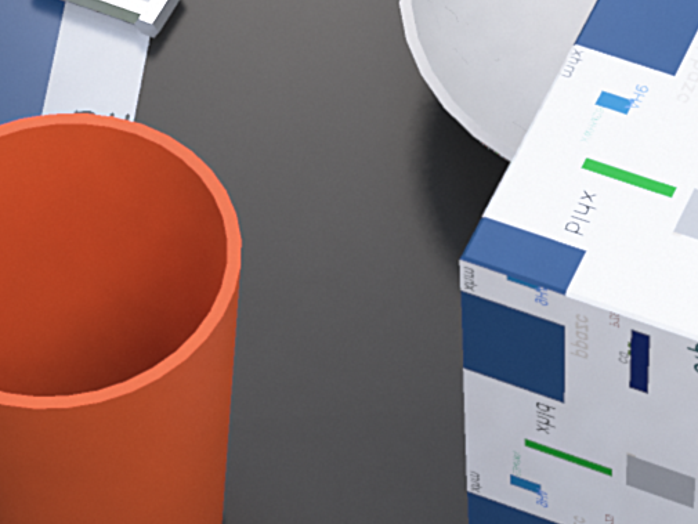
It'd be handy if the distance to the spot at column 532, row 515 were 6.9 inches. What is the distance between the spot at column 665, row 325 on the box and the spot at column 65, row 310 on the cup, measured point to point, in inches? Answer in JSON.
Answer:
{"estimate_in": 7.6}
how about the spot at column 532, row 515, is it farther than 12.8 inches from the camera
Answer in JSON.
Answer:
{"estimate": true}
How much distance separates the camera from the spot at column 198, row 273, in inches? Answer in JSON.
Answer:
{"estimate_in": 34.2}
